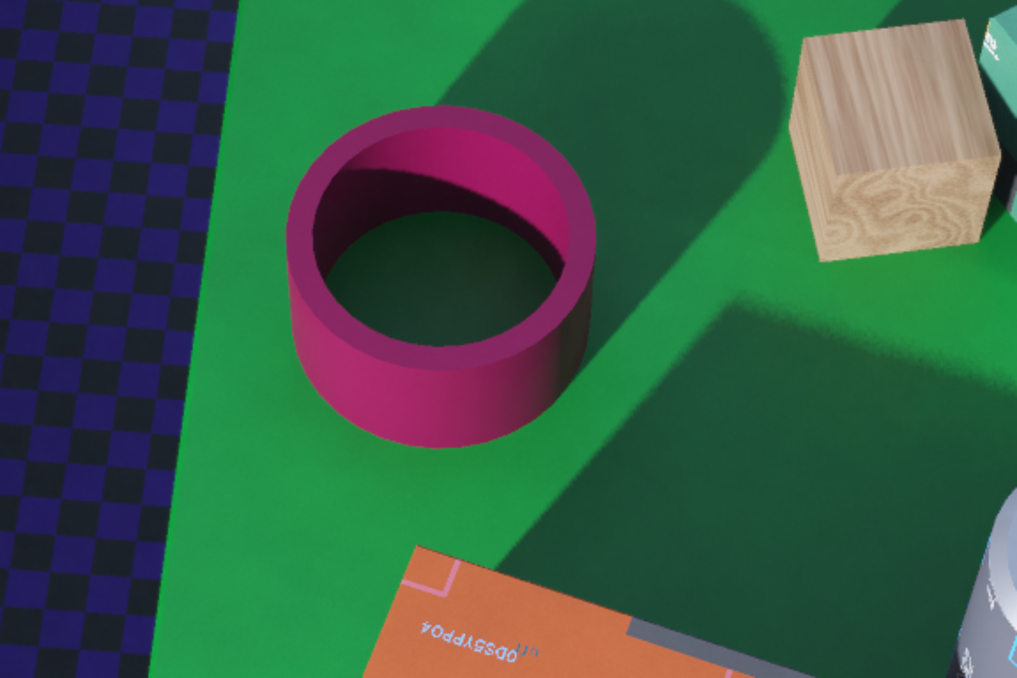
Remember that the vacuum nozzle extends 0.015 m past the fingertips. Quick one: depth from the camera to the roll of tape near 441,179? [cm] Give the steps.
Real size ≈ 8.9 cm
Edges: (289, 277), (593, 277)
Size in pixels = 593 − 289 = 304 px
Focal length ≈ 3320 px
Distance = focal length × real size ÷ size in pixels = 3320 × 8.9 ÷ 304 = 97.2 cm
